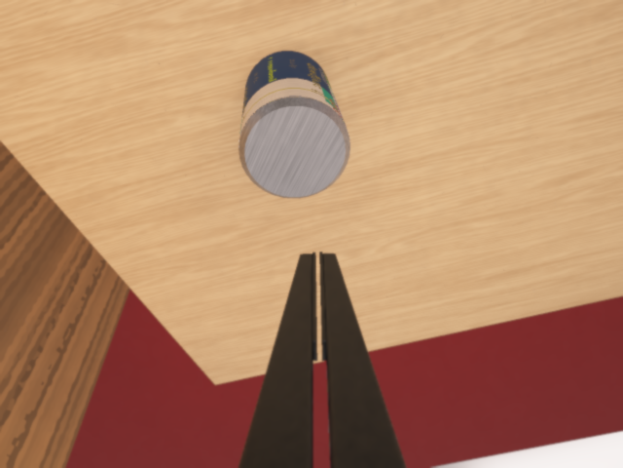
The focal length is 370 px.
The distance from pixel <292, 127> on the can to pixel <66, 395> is 67 centimetres.
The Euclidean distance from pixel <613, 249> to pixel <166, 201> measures 57 centimetres.
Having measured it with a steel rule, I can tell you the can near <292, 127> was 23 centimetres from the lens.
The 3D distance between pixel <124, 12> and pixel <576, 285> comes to 64 centimetres.
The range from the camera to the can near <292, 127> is 23 centimetres.
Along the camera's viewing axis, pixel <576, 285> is 55 centimetres out.
